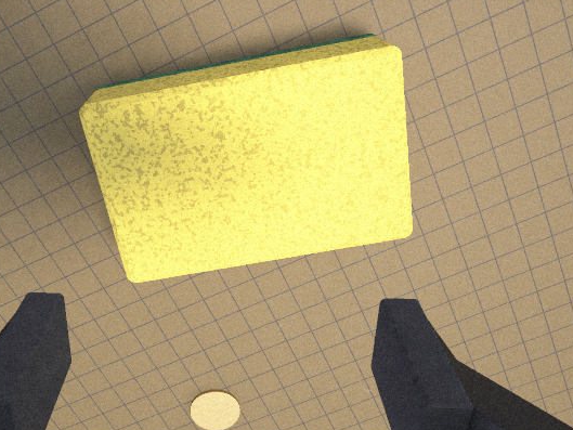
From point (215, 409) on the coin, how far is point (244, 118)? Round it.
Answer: ~15 centimetres.
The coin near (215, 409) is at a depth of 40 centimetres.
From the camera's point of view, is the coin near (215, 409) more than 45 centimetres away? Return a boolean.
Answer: False
